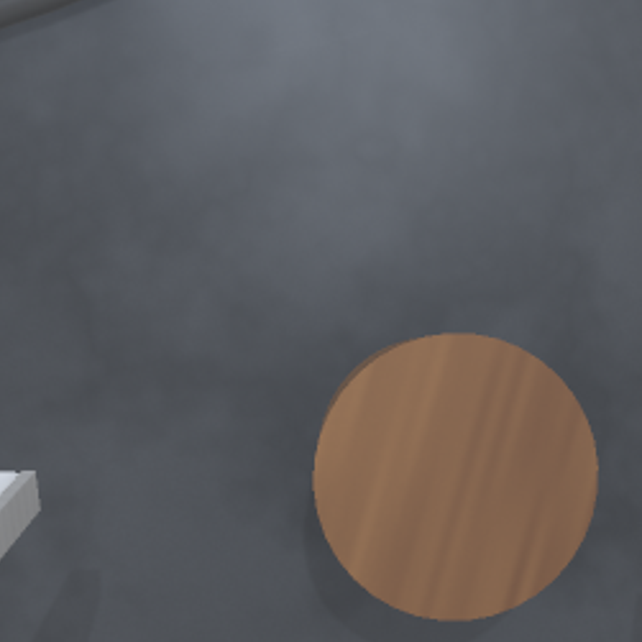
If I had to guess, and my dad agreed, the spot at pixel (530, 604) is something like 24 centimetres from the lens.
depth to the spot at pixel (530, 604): 19.4 centimetres
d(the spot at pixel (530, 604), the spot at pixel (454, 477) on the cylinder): 5.7 centimetres
